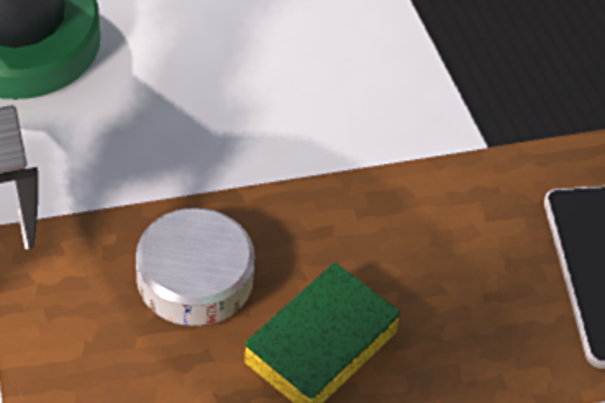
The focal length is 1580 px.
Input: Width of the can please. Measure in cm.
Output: 8.3 centimeters, roughly.
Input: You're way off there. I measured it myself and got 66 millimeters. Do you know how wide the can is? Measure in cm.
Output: 6.6 centimeters
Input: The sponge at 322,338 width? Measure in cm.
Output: 5.3 centimeters wide.
